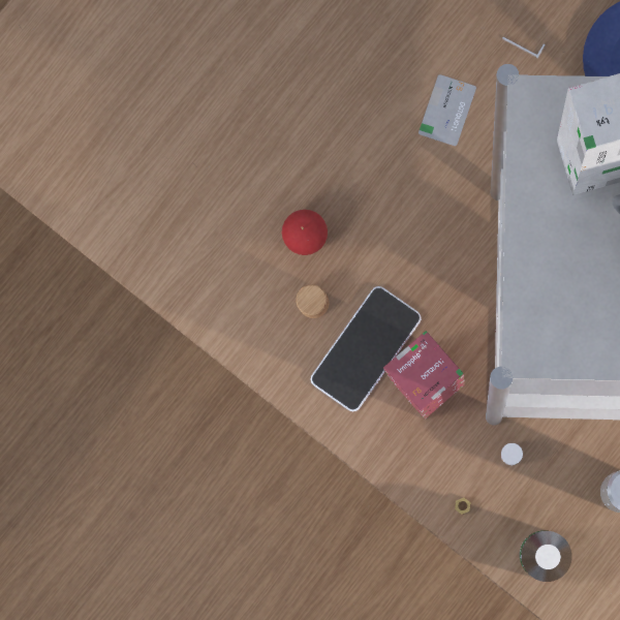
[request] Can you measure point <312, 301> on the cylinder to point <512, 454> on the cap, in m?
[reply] Roughly 0.33m
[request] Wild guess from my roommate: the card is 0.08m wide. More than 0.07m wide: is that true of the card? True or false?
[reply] False
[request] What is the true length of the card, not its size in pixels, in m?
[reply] Roughly 0.09m
